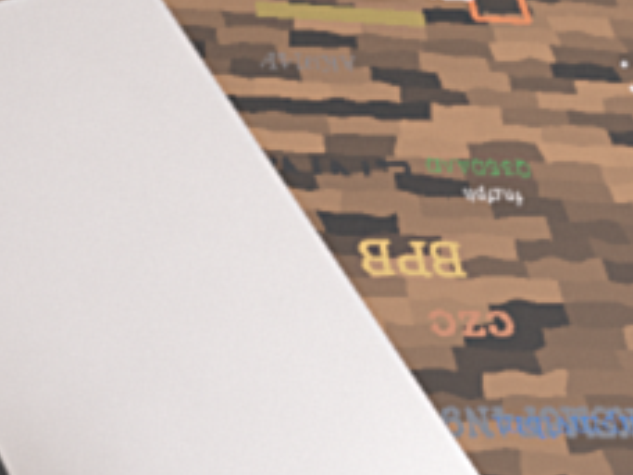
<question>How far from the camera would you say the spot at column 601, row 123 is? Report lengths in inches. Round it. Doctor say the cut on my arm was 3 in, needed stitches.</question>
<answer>Roughly 17 in.</answer>
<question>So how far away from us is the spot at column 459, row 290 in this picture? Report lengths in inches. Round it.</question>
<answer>14 in from the camera.</answer>
